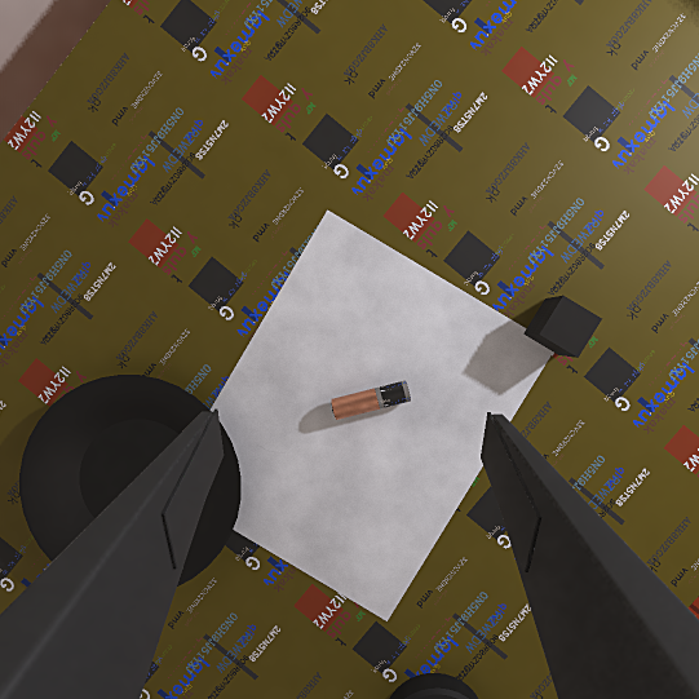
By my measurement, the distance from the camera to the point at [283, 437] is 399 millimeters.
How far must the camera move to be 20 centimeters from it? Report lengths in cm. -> 19.9
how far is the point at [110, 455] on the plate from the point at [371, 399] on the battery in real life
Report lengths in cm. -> 23.2
